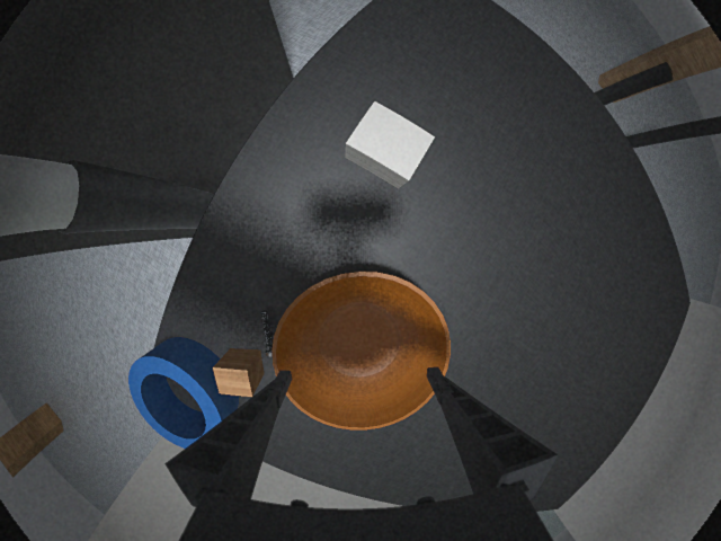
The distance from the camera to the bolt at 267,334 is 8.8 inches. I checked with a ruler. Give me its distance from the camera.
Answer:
8.8 inches
